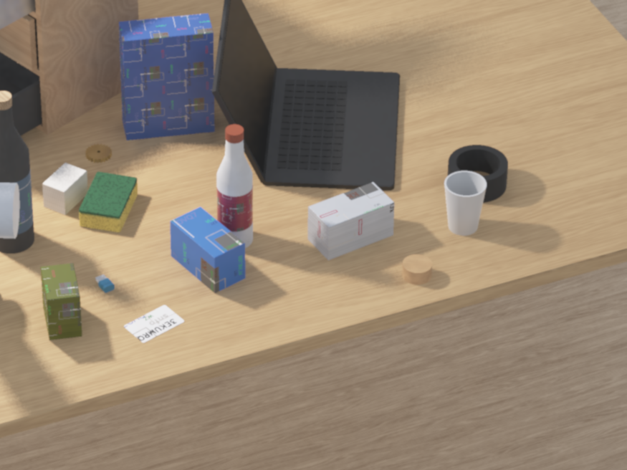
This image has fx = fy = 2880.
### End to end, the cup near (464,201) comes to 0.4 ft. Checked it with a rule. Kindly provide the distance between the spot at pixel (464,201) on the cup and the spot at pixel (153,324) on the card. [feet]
2.1

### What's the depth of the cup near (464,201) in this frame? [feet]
17.9

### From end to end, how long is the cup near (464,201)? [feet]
0.4

